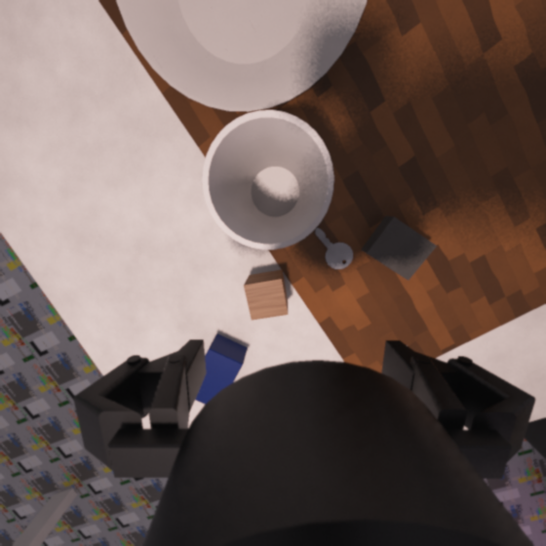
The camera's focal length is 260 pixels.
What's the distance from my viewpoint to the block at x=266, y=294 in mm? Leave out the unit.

215

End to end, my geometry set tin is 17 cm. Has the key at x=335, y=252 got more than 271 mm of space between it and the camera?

no

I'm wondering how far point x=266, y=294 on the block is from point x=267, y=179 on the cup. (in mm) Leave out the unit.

98

